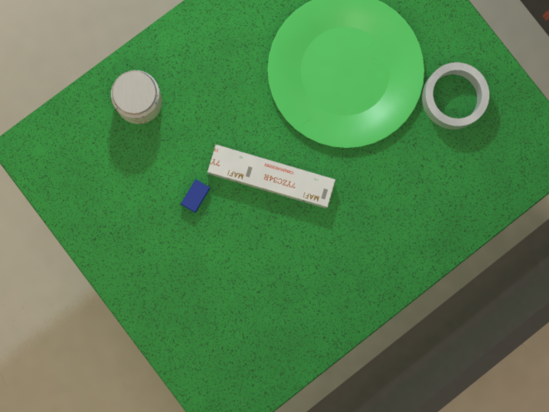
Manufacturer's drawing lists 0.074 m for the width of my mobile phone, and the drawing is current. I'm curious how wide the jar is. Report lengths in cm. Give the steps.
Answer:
Depth ≈ 223.7 cm
Endpoints: (115, 107), (158, 86)
Size in the image = √((158 − 115)² + (107 − 86)²) = 48 px
Focal length ≈ 1500 px
True size = depth × size in the image ÷ focal length = 223.7 × 48 ÷ 1500 = 7.2 cm
